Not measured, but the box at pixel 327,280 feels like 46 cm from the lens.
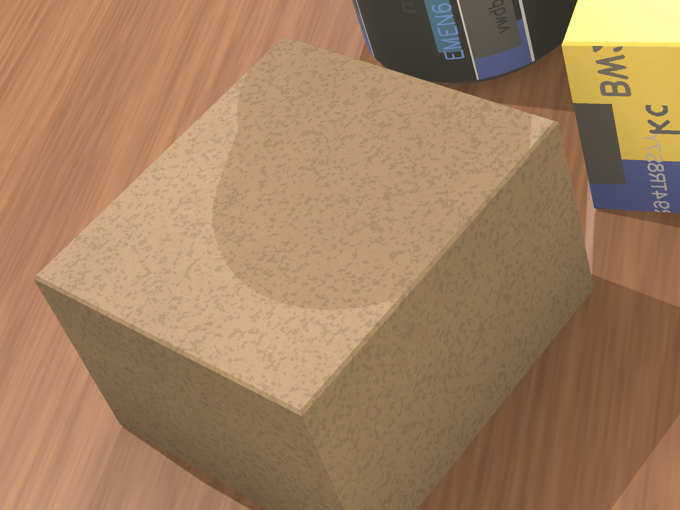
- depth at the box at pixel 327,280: 34.9 cm
